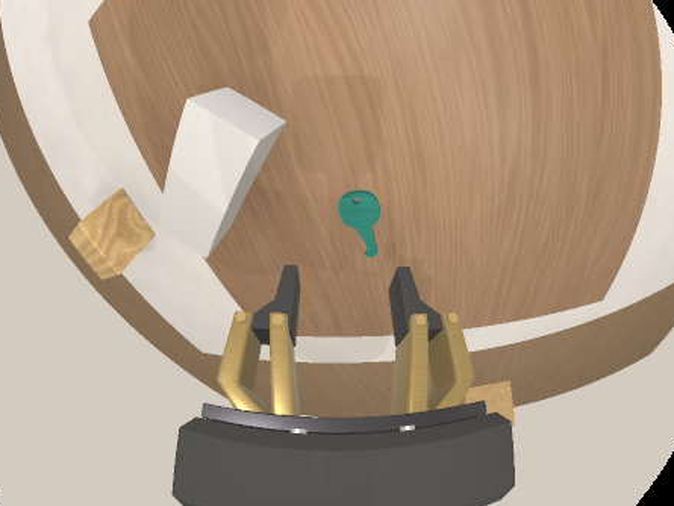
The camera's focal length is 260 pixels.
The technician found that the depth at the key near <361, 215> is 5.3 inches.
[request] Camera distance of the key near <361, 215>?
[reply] 5.3 inches
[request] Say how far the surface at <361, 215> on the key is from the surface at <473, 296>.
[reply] 4.1 inches
